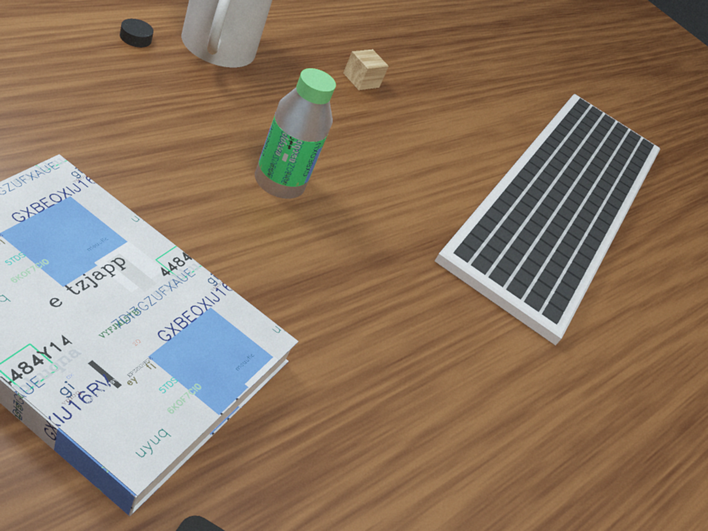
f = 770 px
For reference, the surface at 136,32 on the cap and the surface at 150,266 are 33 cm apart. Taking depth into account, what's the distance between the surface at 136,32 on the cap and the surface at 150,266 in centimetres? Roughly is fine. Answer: 33 cm
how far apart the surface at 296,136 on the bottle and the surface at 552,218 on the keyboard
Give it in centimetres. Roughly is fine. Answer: 31 cm
